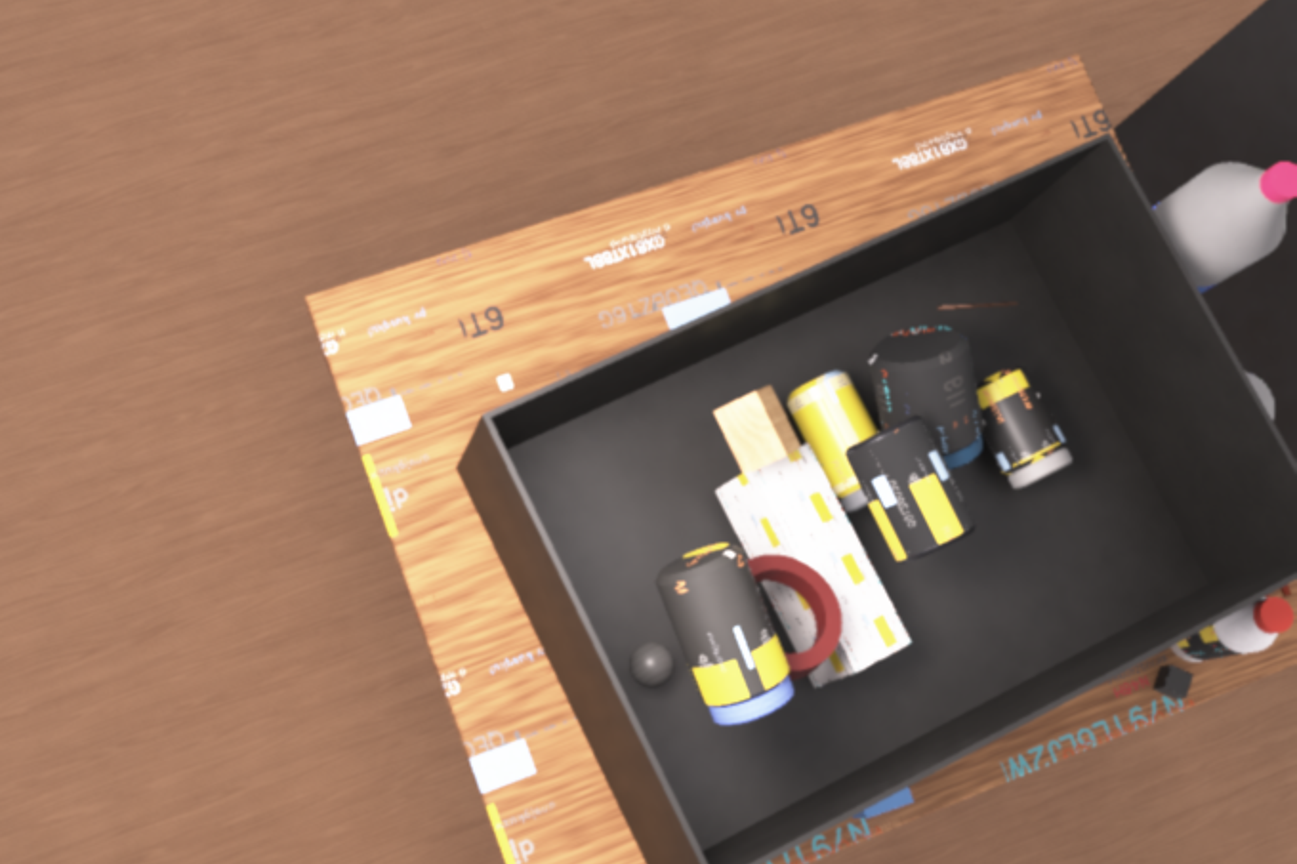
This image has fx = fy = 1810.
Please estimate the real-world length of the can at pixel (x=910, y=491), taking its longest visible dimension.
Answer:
0.11 m
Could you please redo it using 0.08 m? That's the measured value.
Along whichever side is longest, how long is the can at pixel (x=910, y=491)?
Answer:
0.08 m
